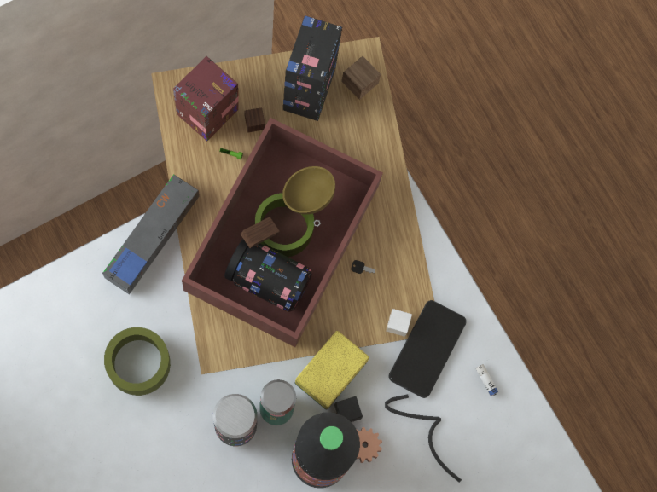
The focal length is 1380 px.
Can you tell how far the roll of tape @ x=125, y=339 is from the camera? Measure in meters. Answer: 2.1 m
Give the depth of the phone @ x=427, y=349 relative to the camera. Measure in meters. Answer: 2.2 m
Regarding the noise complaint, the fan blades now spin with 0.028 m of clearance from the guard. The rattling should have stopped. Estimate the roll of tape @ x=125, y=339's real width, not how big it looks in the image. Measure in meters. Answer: 0.1 m
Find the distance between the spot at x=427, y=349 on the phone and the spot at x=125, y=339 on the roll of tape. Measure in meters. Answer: 0.5 m
